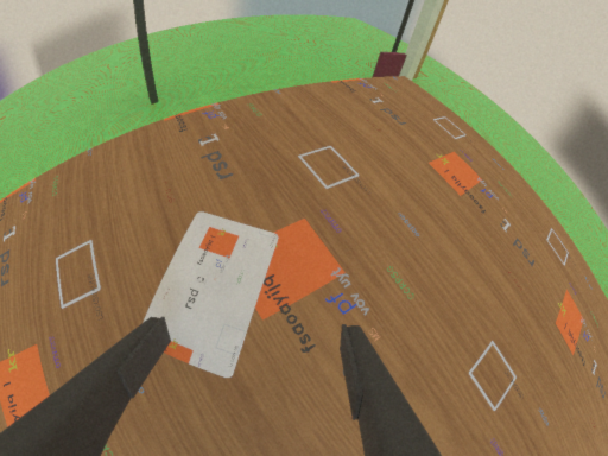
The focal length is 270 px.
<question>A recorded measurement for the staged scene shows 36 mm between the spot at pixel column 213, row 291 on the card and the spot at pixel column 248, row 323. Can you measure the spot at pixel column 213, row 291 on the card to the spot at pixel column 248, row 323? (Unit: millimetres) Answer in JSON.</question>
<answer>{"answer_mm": 36}</answer>
